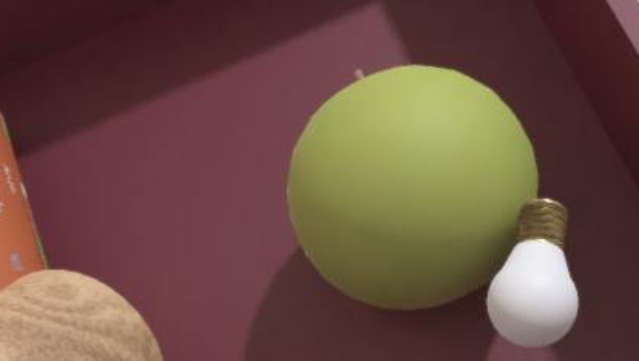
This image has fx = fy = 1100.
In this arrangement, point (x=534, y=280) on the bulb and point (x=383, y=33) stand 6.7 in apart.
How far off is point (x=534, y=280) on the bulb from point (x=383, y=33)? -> 6.7 in.
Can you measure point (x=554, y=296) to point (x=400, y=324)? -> 3.8 in.
